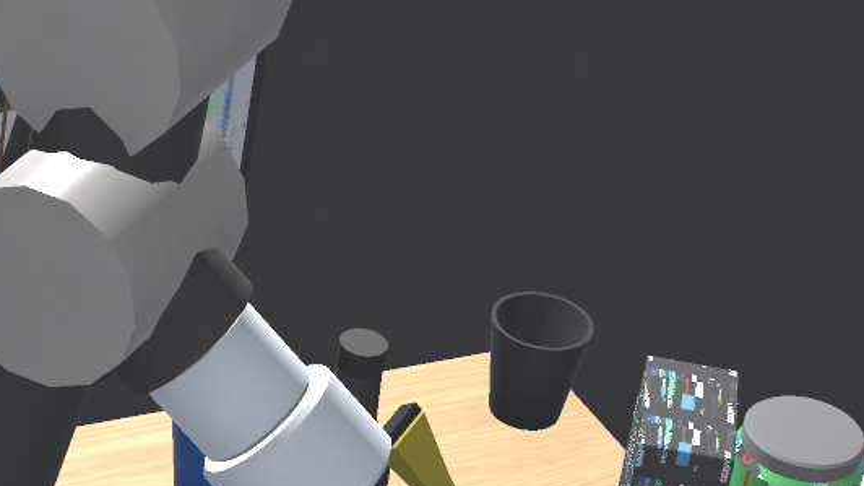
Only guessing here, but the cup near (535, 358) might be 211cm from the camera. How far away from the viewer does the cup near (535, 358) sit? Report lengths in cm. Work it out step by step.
Real span ≈ 6.2 cm
Opposite edges: (491, 360), (581, 362)
Apparent span = √((581 − 491)² + (362 − 360)²) = 90 px
Focal length ≈ 3850 px
Depth = focal length × real span / apparent span = 3850 × 6.2 / 90 = 265.2 cm
